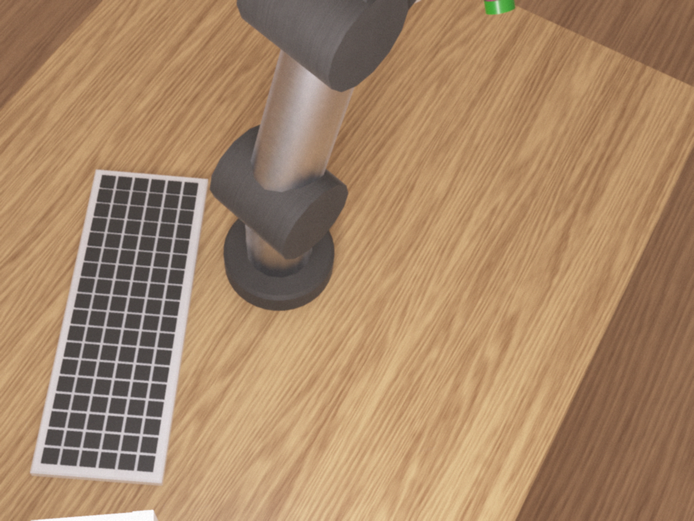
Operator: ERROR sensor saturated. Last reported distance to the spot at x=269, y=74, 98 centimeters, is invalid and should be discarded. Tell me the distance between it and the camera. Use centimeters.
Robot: 123 centimeters
